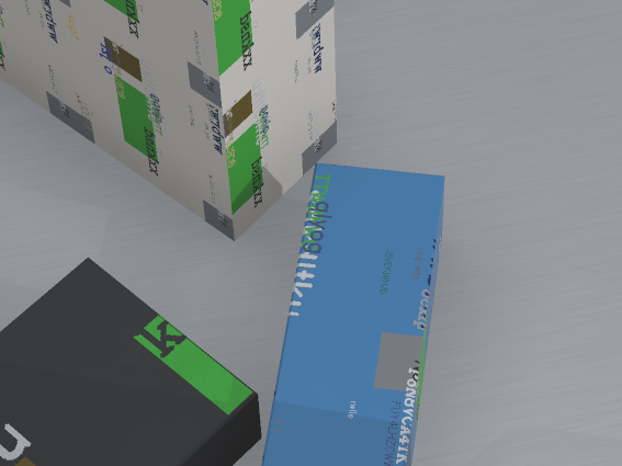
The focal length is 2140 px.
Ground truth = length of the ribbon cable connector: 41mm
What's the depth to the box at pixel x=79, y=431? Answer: 667mm.
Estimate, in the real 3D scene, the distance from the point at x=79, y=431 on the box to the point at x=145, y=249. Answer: 94mm.
